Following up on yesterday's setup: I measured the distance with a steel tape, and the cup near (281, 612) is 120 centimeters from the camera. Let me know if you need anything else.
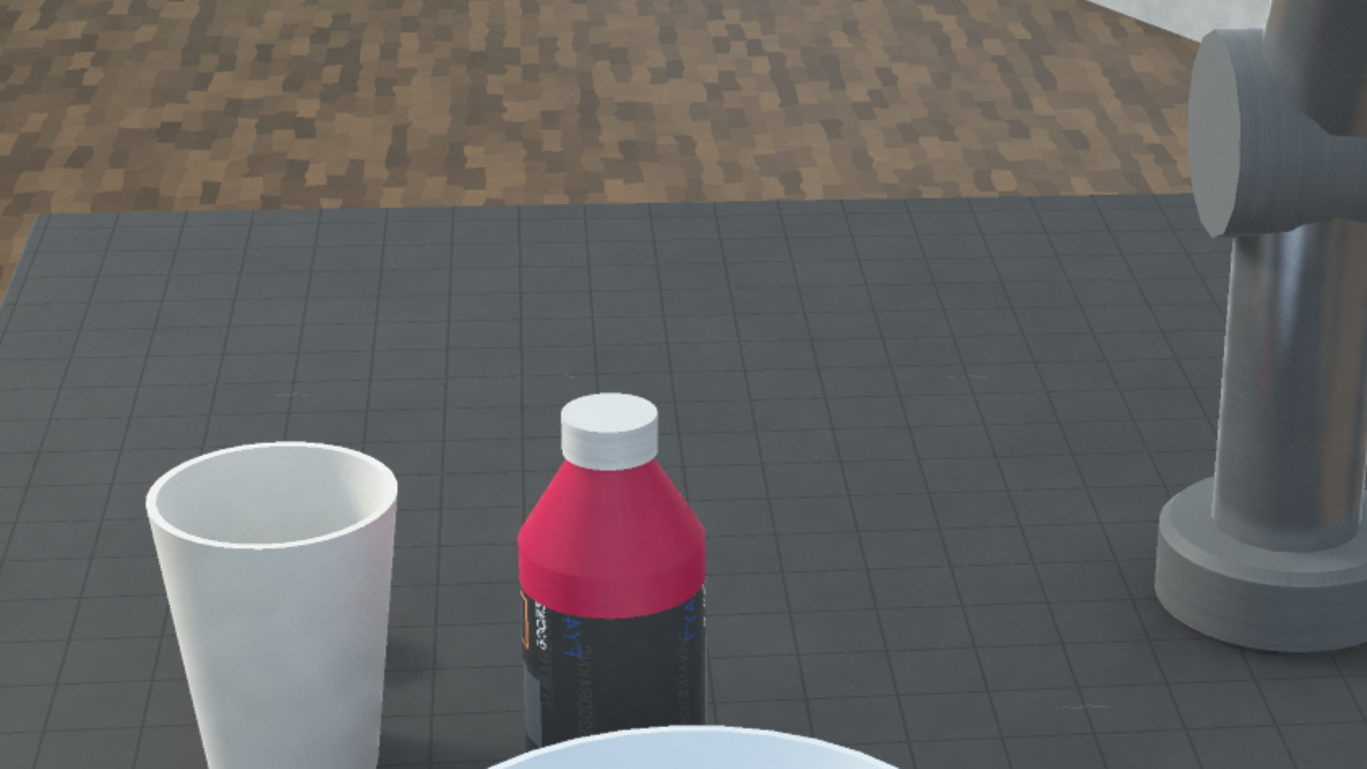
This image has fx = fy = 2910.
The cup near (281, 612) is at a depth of 120 centimeters.
